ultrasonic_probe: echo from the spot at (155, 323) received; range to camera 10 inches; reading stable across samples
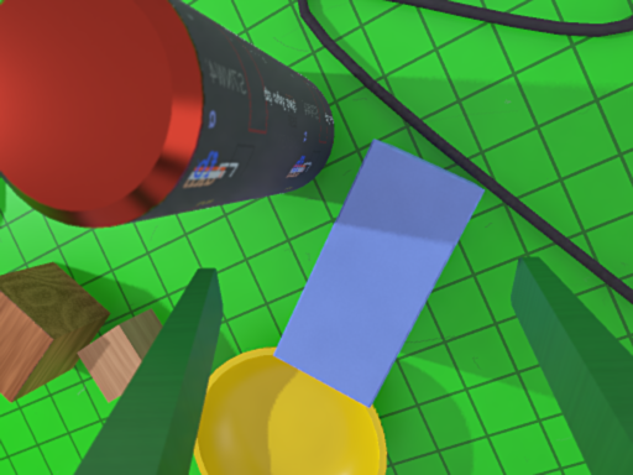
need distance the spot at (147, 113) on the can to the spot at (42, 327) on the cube 6.6 inches
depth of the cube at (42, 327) 8.9 inches
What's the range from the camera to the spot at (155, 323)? 10 inches
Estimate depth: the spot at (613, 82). 7.8 inches
